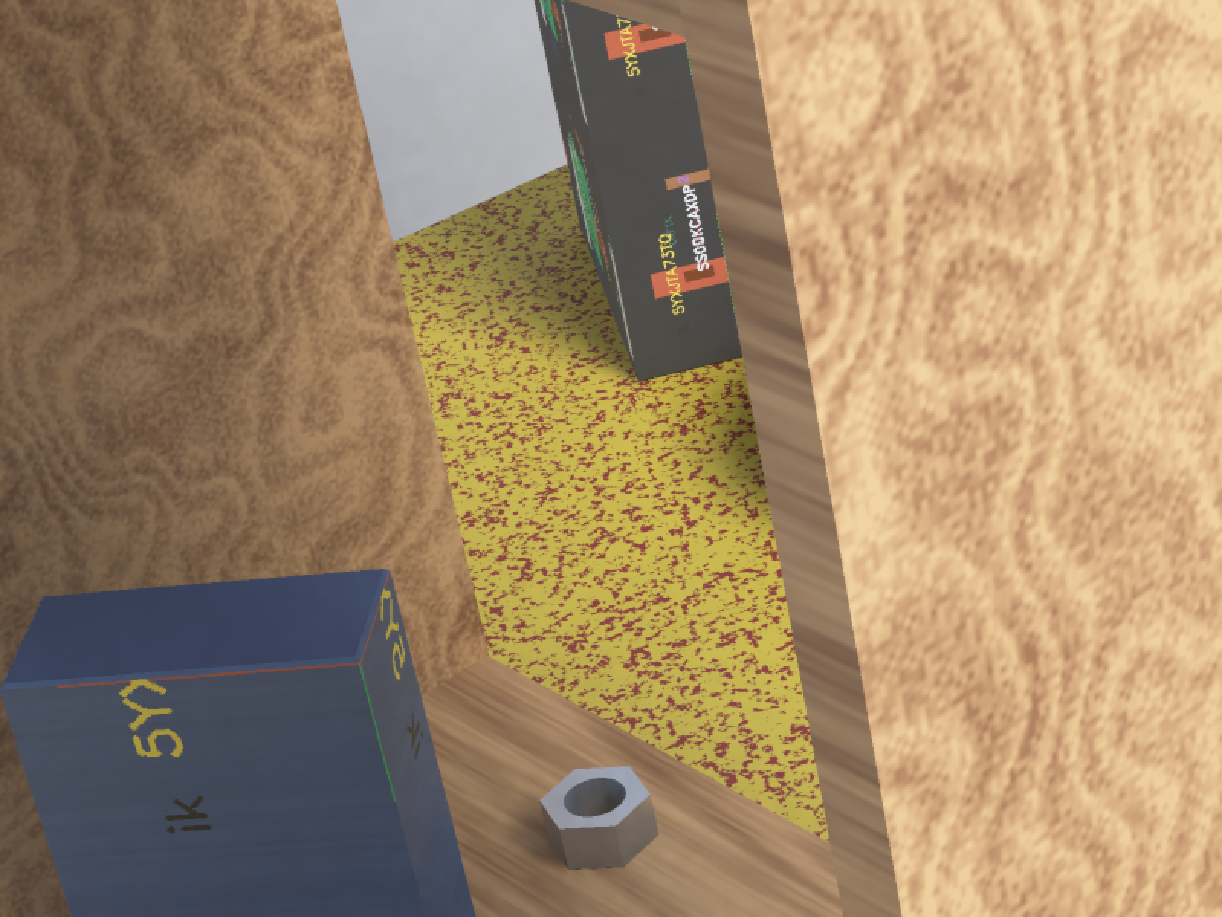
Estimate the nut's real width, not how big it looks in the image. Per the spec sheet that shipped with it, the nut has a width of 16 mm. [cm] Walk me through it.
Physical size = 1.6 cm (from the question)
There's nothing to calculate: the width is 1.6 cm.
